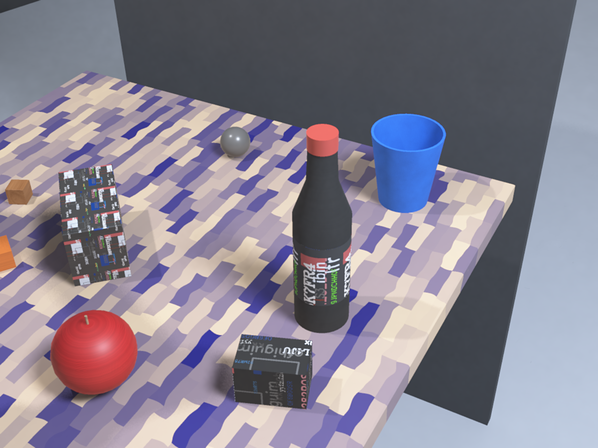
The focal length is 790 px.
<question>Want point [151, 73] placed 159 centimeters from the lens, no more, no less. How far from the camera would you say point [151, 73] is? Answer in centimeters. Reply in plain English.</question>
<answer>Around 143 centimeters.</answer>
